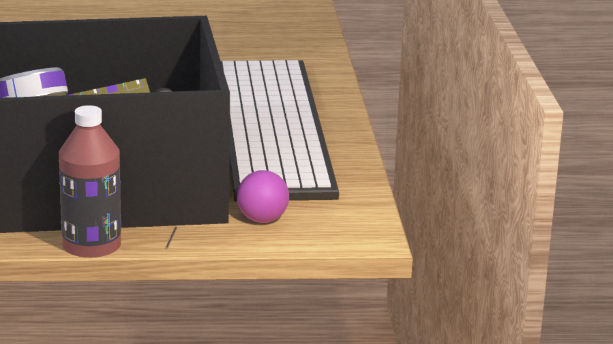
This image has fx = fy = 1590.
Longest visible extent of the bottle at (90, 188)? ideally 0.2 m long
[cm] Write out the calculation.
Depth ≈ 180.5 cm
Opposite edges: (88, 105), (91, 257)
Apparent size = sqrt((91 - 88)^2 + (257 - 105)^2) = 152 px
Real size = depth * apparent size / focal length = 180.5 * 152 / 1590 = 17.3 cm
